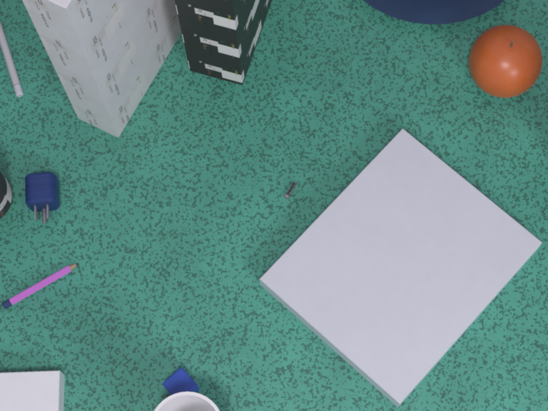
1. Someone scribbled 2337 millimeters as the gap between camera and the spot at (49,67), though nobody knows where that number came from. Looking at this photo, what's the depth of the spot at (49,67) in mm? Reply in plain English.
That's 1272 millimeters.
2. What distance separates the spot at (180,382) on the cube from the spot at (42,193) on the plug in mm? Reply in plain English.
Around 243 millimeters, point to point.
